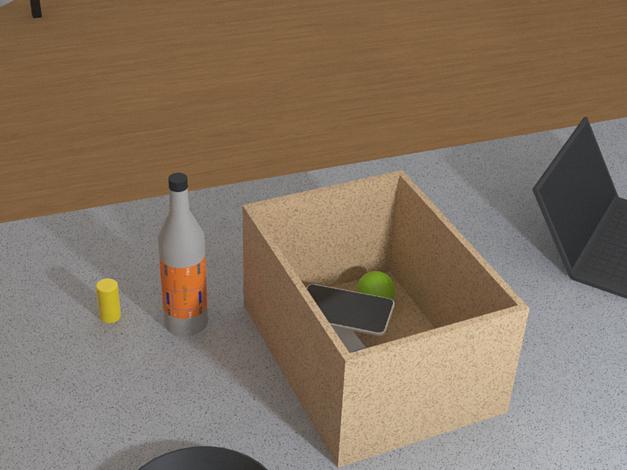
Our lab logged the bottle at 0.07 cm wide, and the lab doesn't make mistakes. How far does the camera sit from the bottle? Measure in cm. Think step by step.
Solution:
0.07 cm can't be right, so I'll go by the picture.
Physical size ≈ 7.4 cm
Opposite edges: (159, 255), (204, 253)
Size in the image = √((204 - 159)² + (255 - 253)²) = 45 px
Focal length ≈ 1010 px
Distance from the camera = focal length · physical size / size in the image = 1010 · 7.4 / 45 = 166.1 cm
